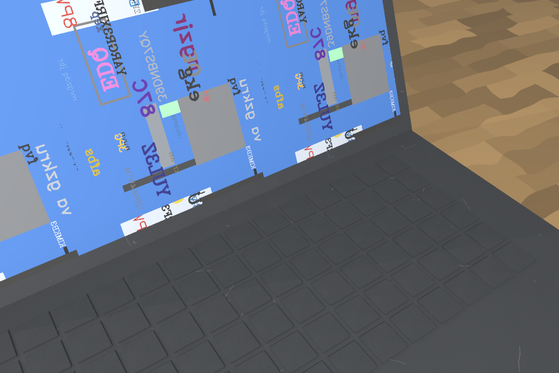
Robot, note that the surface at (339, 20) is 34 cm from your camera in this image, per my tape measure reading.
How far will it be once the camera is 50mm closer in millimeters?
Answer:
290mm
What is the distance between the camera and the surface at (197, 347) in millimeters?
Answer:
251mm
